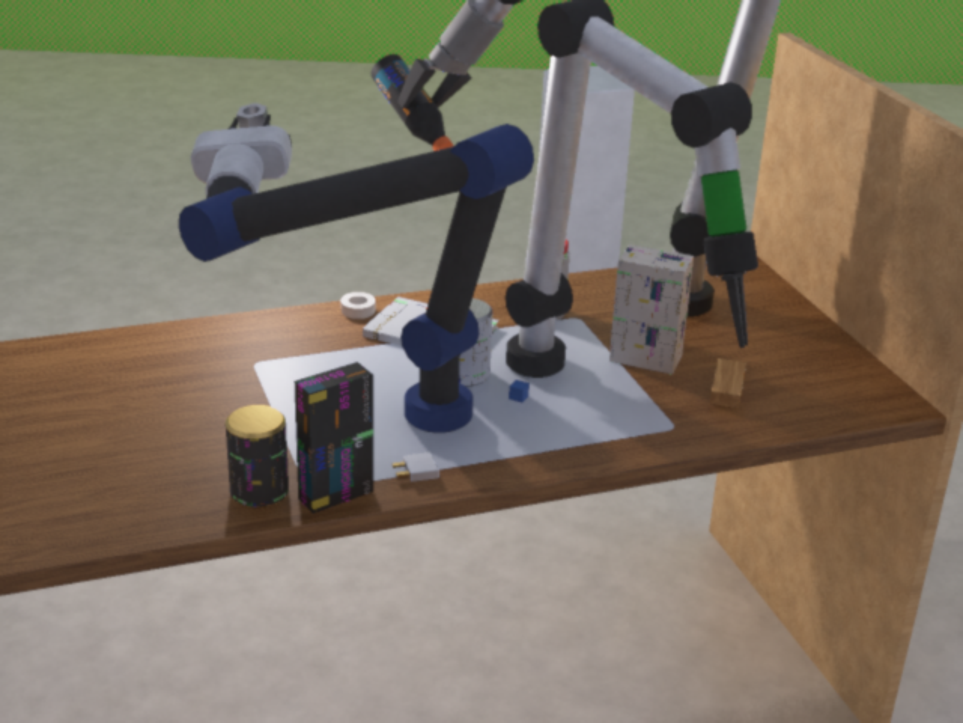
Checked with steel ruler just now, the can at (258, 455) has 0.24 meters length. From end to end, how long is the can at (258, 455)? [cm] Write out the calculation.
Real span = 24.0 cm (as stated)
There's nothing to calculate: the length is 24.0 cm.
